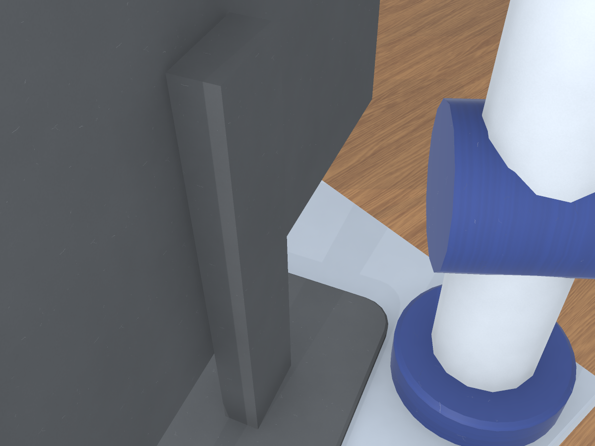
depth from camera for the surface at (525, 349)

approx. 15.9 in

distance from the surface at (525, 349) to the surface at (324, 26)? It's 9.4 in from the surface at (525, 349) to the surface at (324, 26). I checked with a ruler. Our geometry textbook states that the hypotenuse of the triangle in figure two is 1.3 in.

9.4 in

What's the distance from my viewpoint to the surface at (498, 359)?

approx. 16.1 in

